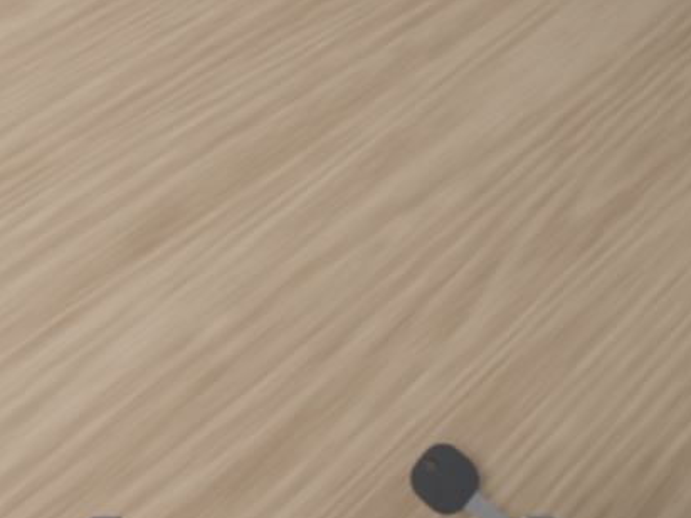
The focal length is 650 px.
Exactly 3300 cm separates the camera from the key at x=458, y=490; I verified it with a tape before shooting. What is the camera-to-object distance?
It looks closer to 20.6 cm, so I'd double-check that 3300 cm.
